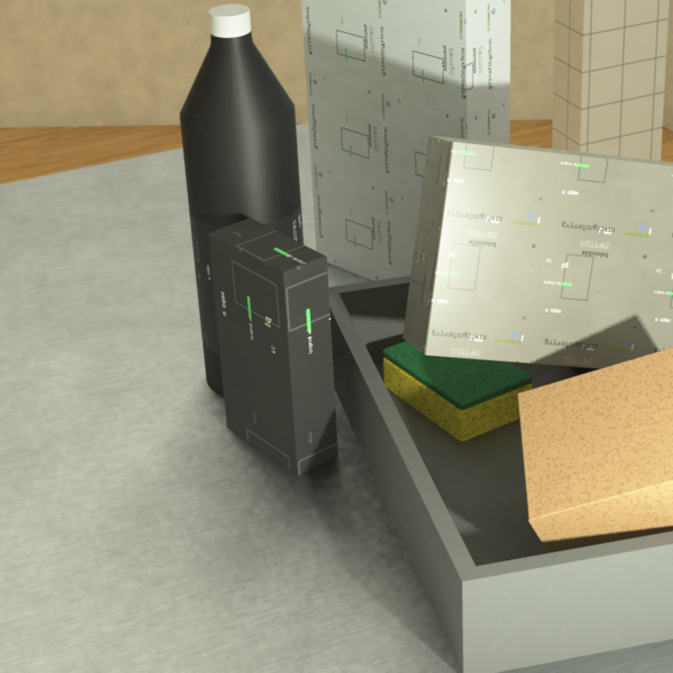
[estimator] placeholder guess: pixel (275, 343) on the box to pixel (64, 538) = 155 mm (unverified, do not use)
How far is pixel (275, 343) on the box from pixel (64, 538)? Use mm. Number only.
204
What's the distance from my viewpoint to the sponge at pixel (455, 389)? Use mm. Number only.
1223
